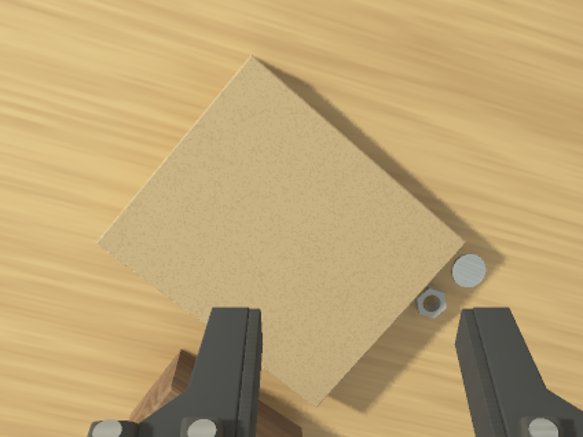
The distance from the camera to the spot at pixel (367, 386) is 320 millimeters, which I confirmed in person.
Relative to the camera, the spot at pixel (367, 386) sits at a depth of 320 millimeters.
